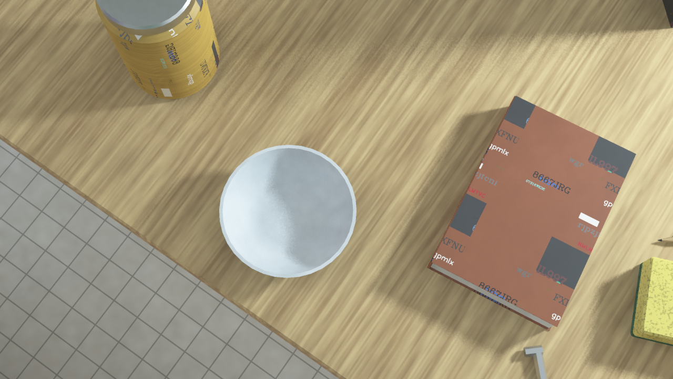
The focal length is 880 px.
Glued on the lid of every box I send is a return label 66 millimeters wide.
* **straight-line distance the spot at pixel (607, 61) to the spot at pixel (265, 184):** 353 millimeters
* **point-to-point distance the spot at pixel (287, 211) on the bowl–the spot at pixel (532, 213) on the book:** 221 millimeters
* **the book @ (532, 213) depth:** 785 millimeters
